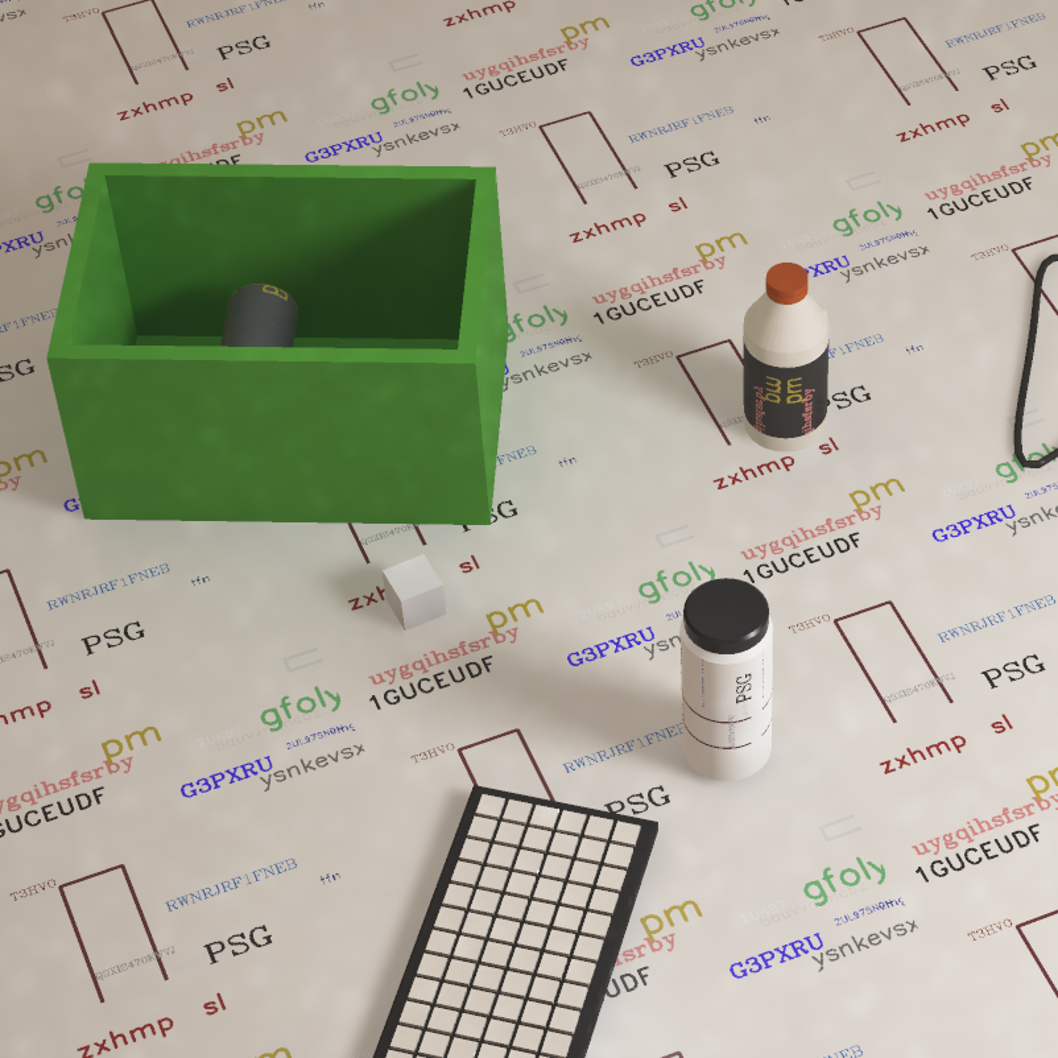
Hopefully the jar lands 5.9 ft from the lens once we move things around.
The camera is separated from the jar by 7.1 ft.
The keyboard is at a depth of 7 ft.
